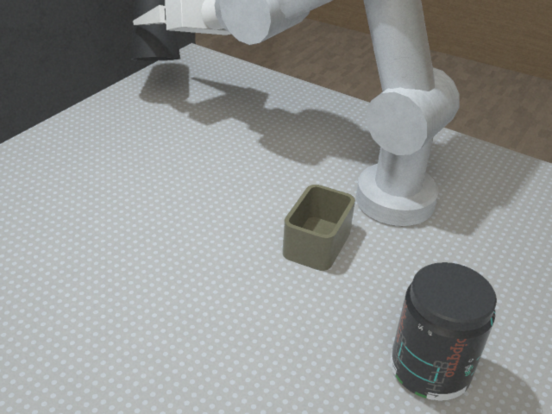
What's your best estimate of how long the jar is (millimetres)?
around 138 mm
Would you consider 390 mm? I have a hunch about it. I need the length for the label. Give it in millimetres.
around 138 mm
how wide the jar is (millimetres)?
around 82 mm
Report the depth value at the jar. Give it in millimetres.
around 584 mm
